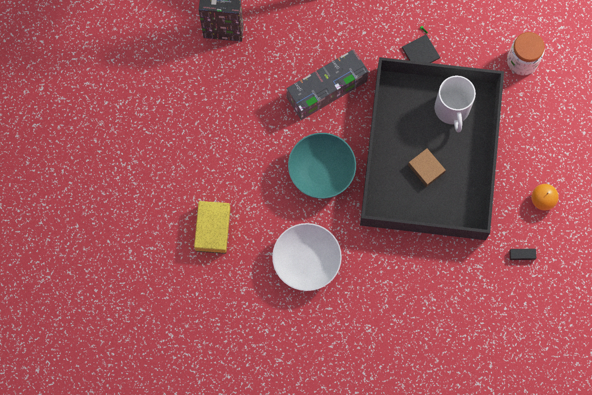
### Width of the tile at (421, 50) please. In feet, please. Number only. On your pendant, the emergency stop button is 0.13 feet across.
0.2

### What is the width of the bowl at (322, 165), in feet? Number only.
0.5

